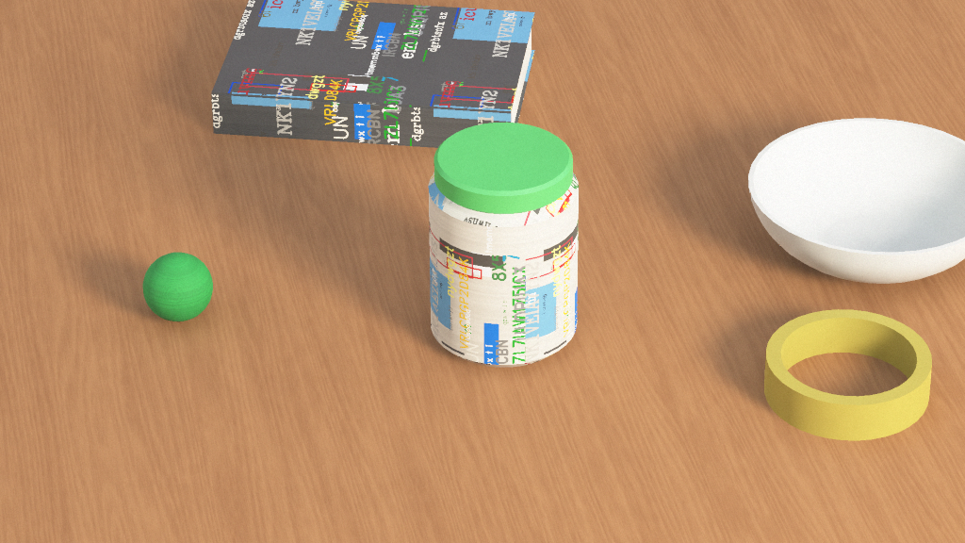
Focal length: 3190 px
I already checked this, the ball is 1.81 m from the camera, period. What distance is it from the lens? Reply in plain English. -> It's 1.81 m, as stated.
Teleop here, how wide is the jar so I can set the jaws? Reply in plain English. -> 0.08 m wide.
